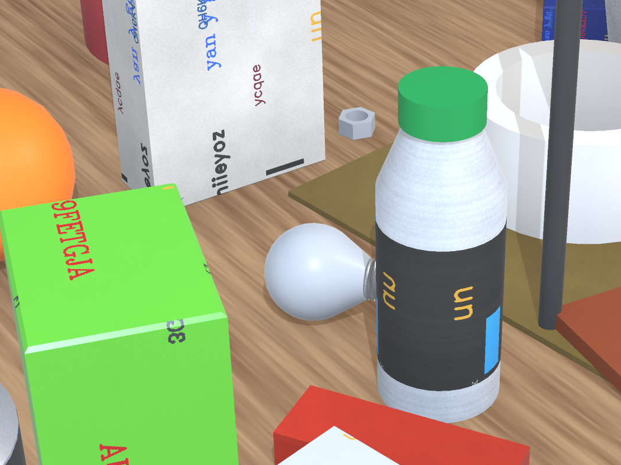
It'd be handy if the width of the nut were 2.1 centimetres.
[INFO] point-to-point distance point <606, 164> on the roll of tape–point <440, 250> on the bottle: 14 centimetres
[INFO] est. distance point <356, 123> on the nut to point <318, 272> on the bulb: 16.1 centimetres
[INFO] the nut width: 1.7 centimetres
